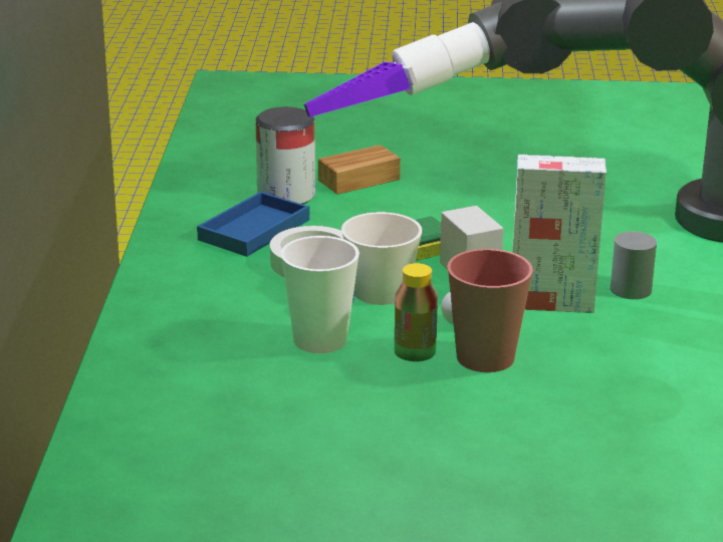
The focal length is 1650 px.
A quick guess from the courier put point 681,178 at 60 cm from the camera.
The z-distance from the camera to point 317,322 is 173 cm.
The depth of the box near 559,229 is 180 cm.
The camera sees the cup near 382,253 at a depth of 181 cm.
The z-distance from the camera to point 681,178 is 217 cm.
